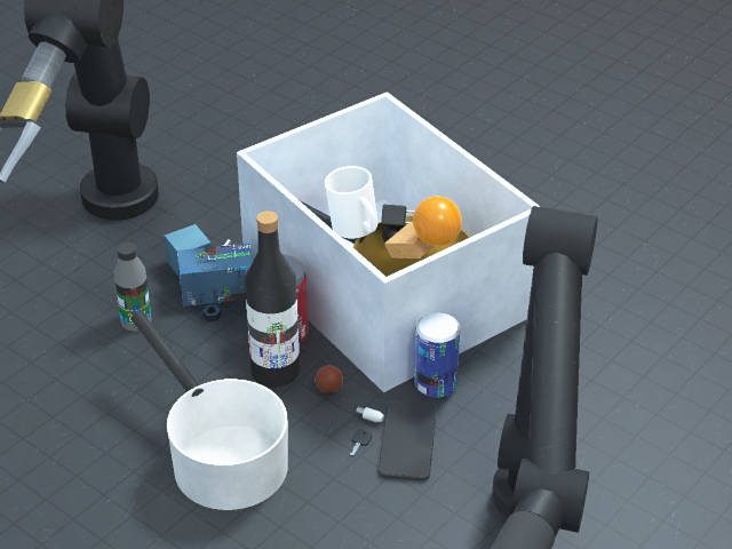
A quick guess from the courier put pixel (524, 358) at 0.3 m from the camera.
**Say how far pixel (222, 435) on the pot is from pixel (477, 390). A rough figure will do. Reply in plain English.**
0.4 m or so.

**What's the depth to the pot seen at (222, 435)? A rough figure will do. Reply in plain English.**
It's roughly 2.2 m from the lens.

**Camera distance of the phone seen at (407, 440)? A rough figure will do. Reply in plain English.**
I'd estimate 2.2 m.

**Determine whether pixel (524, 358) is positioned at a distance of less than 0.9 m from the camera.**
No.

